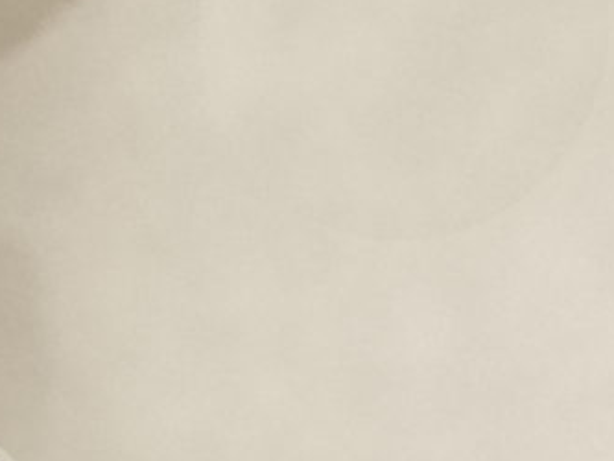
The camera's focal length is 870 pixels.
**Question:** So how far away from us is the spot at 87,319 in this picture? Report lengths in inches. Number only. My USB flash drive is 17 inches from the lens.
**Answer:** 6

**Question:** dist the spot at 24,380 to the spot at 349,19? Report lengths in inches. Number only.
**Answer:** 3

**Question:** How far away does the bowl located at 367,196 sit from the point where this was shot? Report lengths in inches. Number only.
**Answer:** 7

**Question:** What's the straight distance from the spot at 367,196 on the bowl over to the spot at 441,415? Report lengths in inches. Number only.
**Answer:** 2

